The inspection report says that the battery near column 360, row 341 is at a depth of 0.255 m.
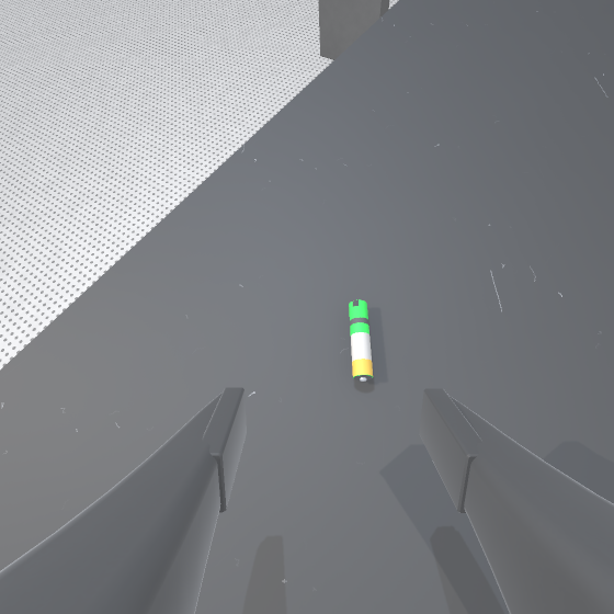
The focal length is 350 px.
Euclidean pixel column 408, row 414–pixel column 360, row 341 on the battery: 0.061 m
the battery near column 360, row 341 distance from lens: 0.255 m
